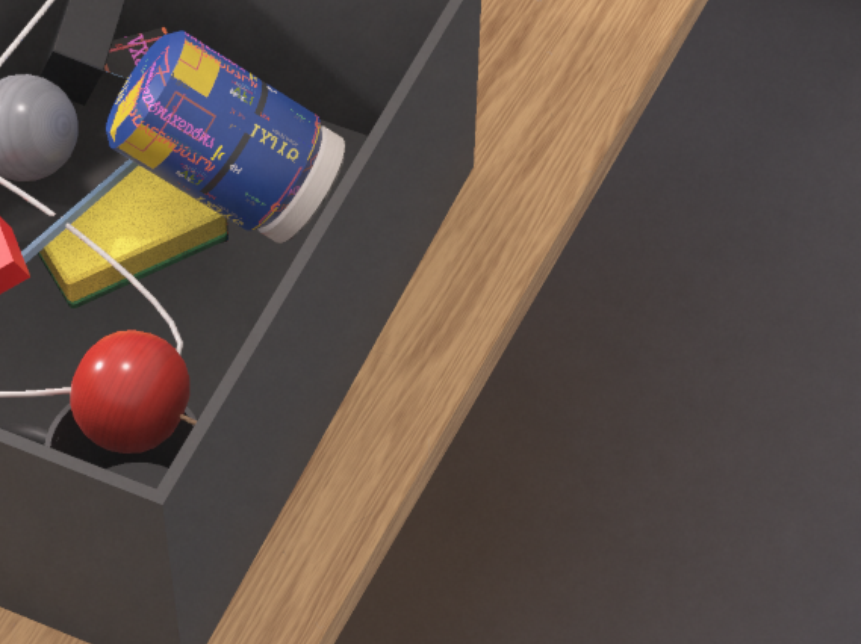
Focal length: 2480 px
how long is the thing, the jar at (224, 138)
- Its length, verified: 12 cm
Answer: 12 cm
